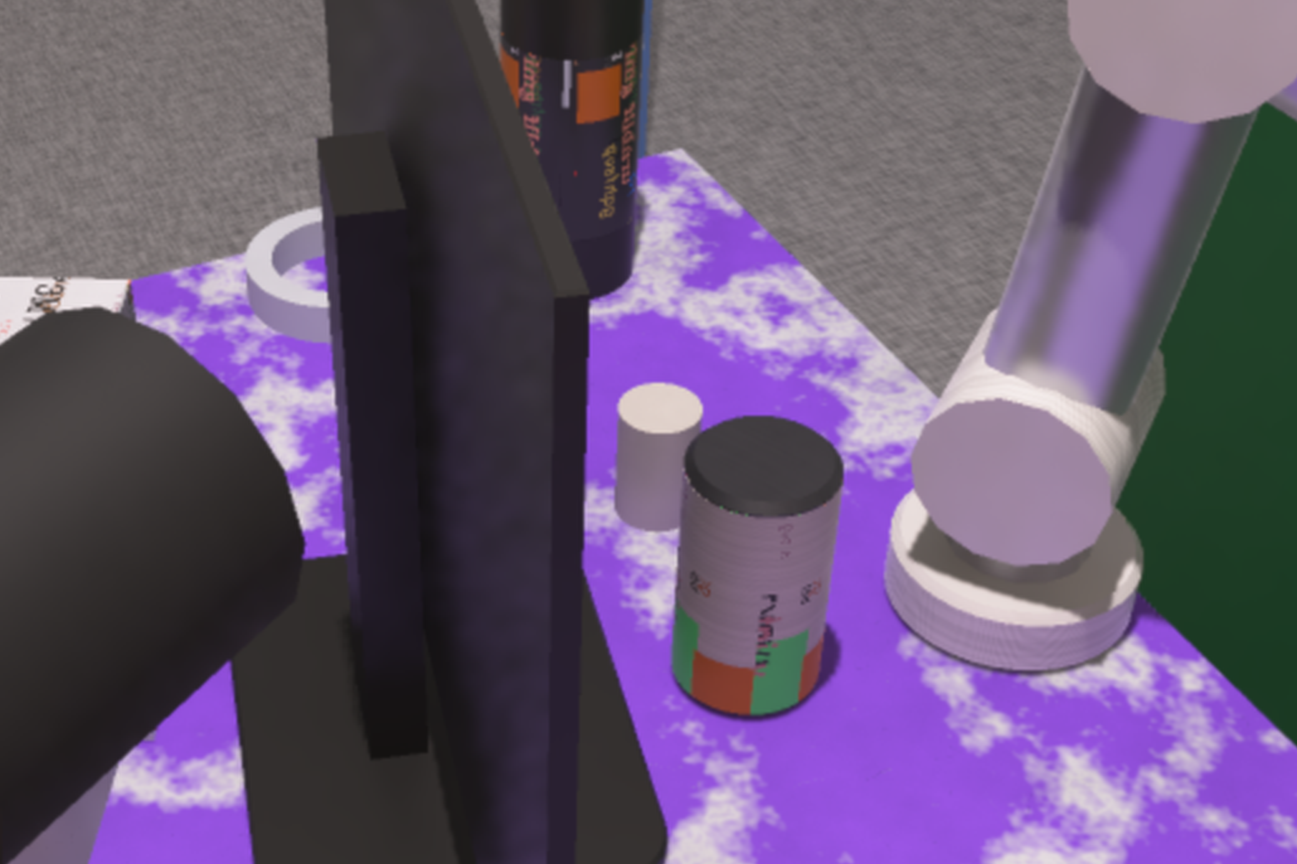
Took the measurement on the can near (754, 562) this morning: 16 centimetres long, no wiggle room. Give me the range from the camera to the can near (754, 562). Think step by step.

Actual size: about 16.0 cm (from the question)
Opposite edges: (747, 714), (766, 415)
Size in pixels = sqrt((766 - 747)^2 + (714 - 415)^2) = 300 px
Focal length: about 2050 px
Distance = focal length * actual size / size in pixels = 2050 * 16.0 / 300 = 109.3 cm
